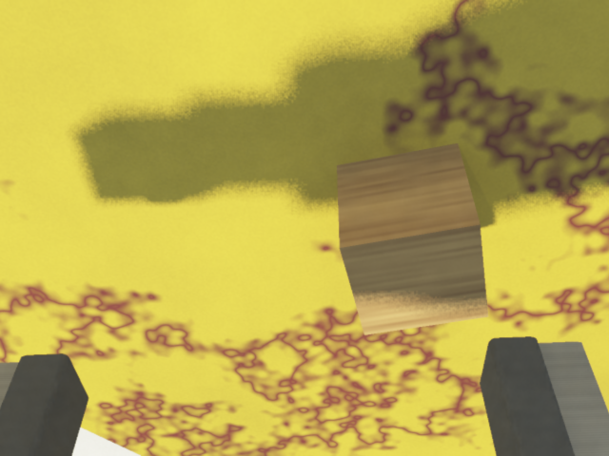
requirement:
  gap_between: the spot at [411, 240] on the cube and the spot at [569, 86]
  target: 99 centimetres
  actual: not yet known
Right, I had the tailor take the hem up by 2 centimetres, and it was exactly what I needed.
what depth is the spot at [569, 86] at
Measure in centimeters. 13.5 cm
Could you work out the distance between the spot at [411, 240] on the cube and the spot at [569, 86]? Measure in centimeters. 4.8 cm
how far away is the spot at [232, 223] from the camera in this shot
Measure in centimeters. 16.3 cm
